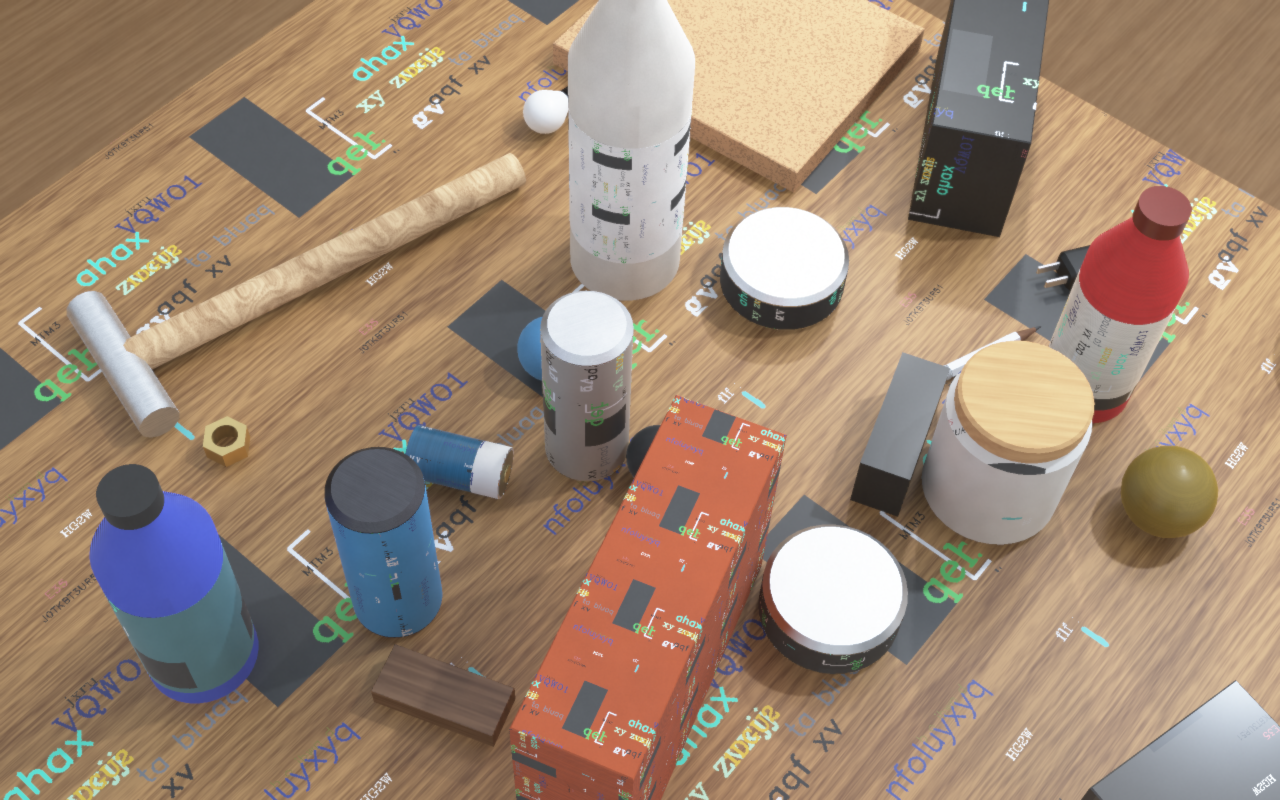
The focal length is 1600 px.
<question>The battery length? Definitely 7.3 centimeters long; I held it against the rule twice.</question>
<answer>7.3 centimeters</answer>
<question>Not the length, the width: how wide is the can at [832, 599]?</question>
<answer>roughly 9.2 centimeters</answer>
